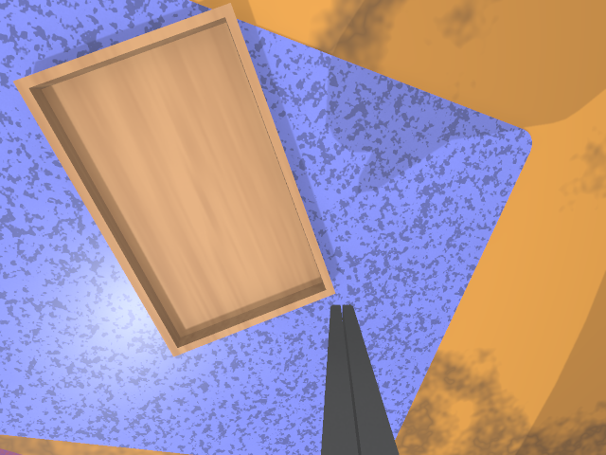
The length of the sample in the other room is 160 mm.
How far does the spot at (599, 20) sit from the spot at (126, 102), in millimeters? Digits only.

218

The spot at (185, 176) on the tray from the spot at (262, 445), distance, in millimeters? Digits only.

164

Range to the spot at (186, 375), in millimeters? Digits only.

196

